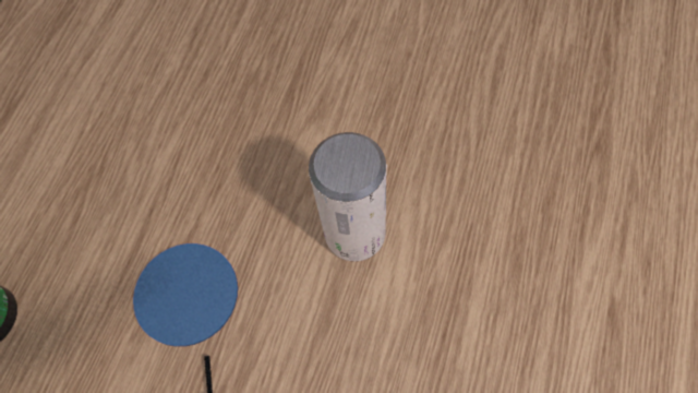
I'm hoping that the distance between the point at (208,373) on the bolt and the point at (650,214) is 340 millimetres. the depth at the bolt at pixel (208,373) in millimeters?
466
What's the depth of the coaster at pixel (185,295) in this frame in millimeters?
498
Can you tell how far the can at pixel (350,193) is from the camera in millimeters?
387
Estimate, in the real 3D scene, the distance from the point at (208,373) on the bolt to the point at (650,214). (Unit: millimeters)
396
